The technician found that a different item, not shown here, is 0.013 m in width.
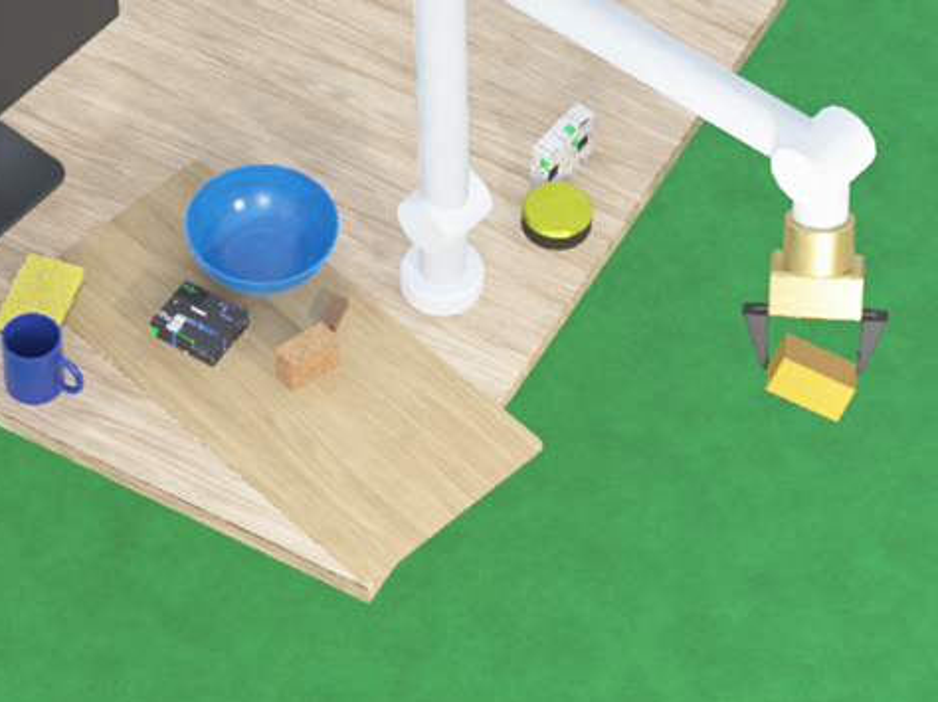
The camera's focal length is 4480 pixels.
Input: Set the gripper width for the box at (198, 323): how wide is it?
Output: 0.09 m.
